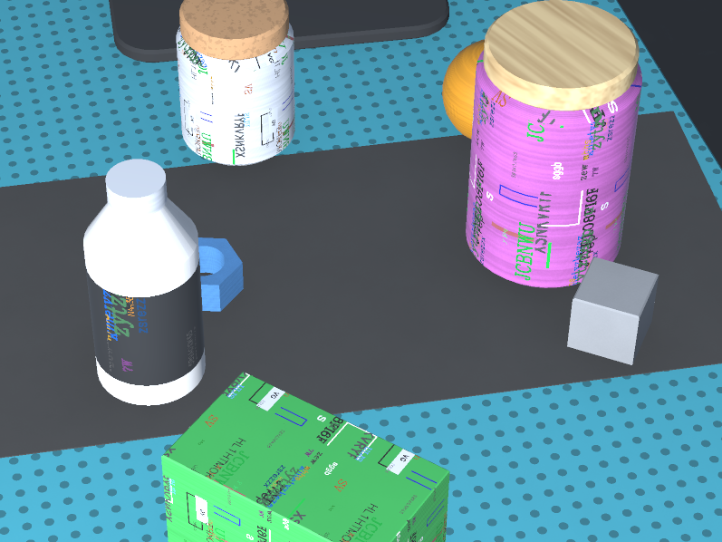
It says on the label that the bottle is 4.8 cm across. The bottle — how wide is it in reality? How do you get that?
Physical span = 4.8 cm (as stated)
Answer: 4.8 cm
